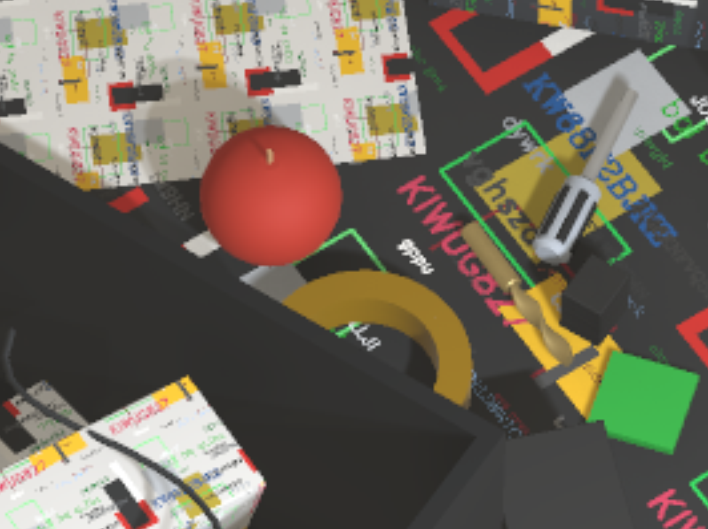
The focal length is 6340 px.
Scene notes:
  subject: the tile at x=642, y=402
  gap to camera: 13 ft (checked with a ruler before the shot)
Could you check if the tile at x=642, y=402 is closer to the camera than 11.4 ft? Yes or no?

No.

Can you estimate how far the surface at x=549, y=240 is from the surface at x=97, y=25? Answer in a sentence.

A straight line from the surface at x=97, y=25 to the surface at x=549, y=240 would be 1.1 ft long.

